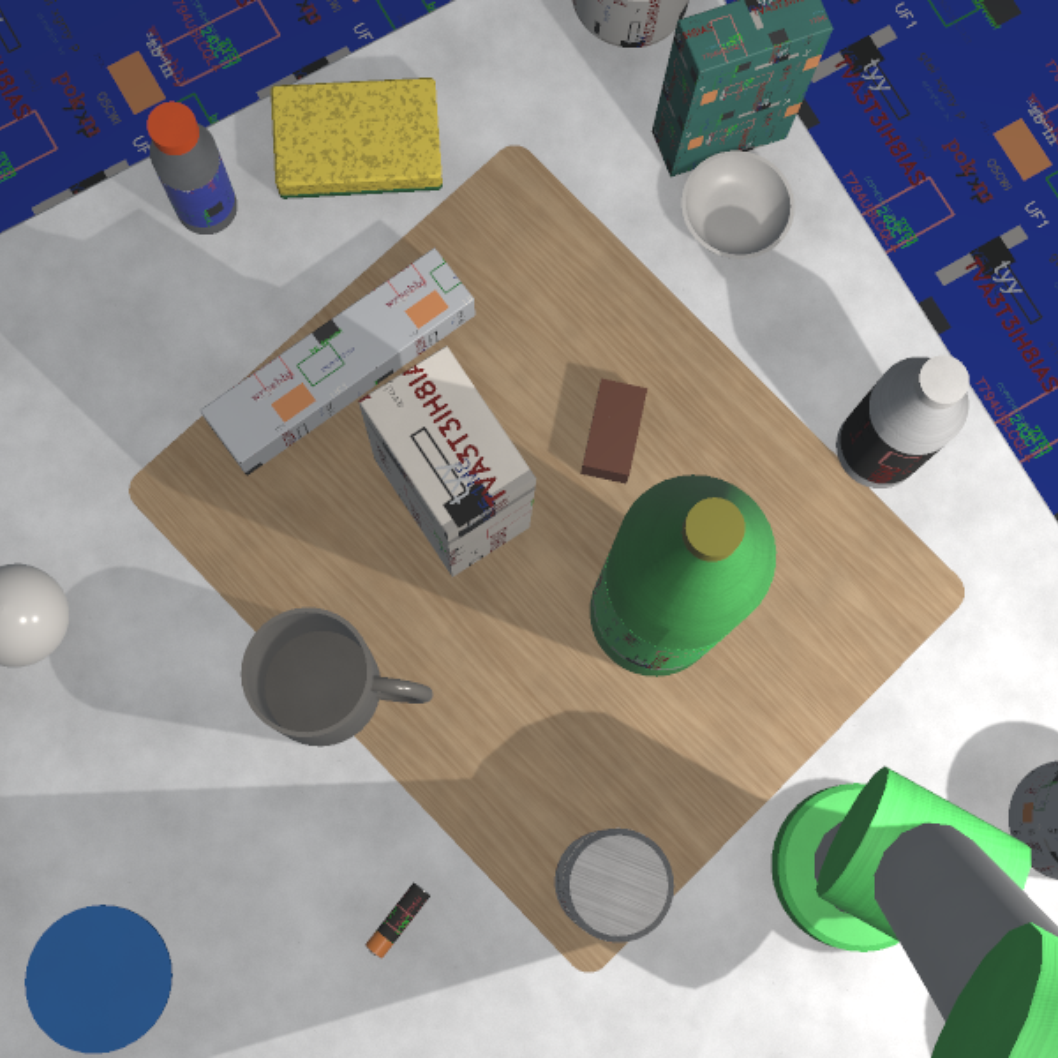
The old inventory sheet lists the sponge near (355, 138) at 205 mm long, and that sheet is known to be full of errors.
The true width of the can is 69 mm.
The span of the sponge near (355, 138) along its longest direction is 113 mm.
